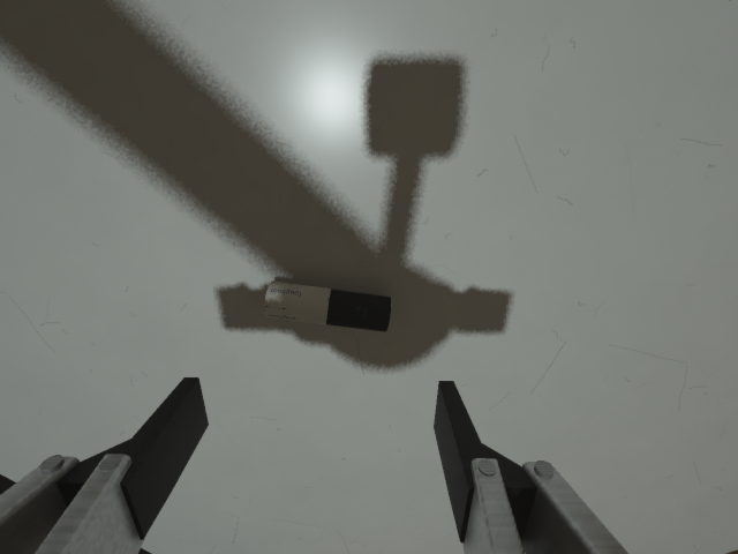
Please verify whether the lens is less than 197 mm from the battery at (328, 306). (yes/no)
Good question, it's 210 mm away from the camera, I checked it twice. No
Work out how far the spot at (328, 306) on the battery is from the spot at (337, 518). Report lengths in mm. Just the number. 254
